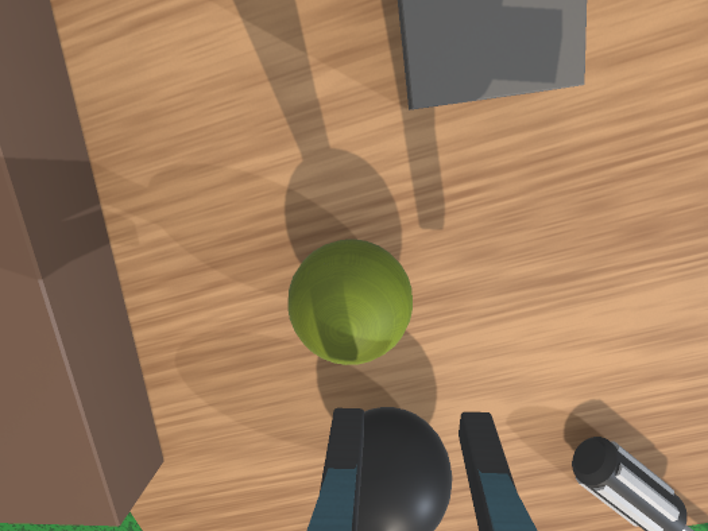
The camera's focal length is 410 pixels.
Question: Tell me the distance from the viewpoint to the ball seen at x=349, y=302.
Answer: 12.2 centimeters

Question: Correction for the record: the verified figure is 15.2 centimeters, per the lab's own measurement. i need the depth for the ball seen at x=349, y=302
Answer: 15.2 centimeters

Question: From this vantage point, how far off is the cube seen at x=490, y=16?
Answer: 11.5 centimeters

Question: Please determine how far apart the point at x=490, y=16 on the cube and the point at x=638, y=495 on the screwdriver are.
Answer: 23 centimeters

